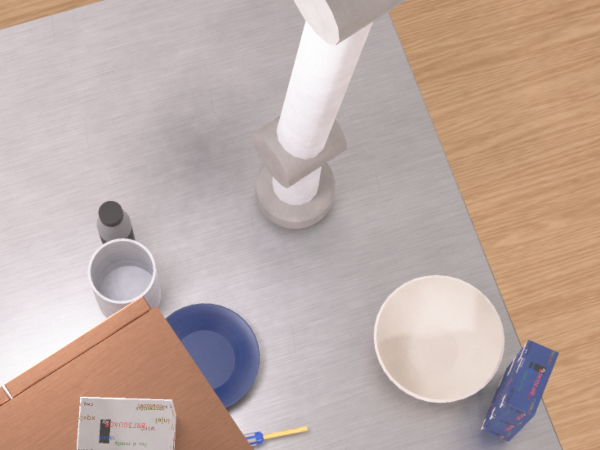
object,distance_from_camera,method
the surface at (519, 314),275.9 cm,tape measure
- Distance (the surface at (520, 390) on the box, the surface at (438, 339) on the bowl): 20.5 cm.
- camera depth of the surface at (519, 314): 275.9 cm.
